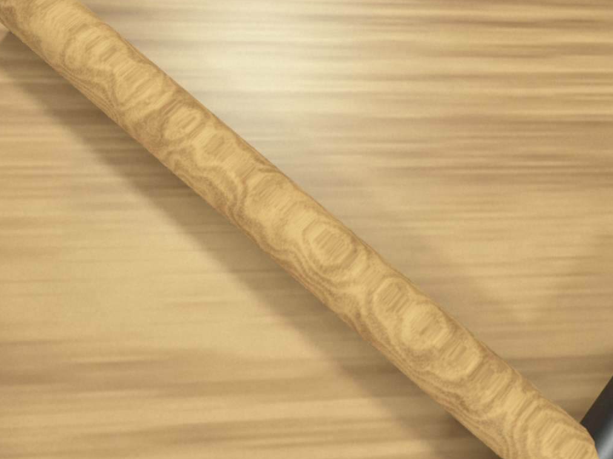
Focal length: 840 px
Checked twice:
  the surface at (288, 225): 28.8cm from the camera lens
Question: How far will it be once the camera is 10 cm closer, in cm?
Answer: 18.8 cm

